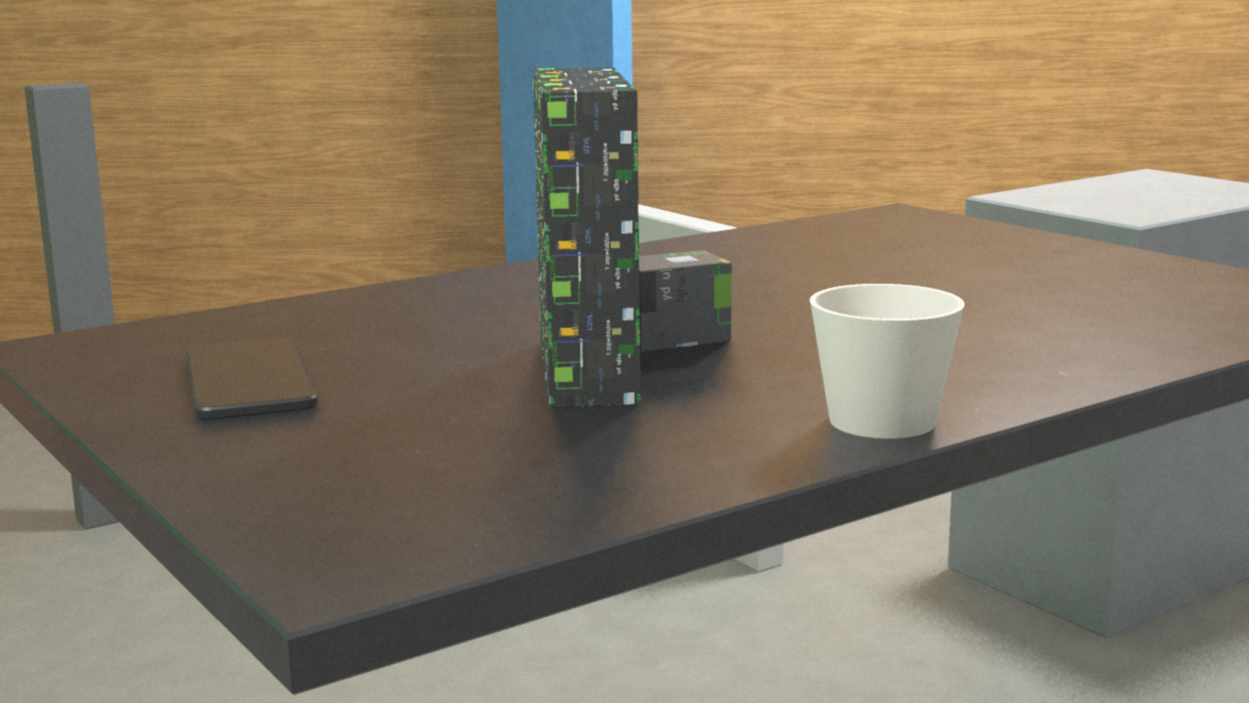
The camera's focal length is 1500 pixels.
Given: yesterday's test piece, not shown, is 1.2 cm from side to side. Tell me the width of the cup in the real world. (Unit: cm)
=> 7.6 cm.
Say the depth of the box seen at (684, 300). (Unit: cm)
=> 108.7 cm.
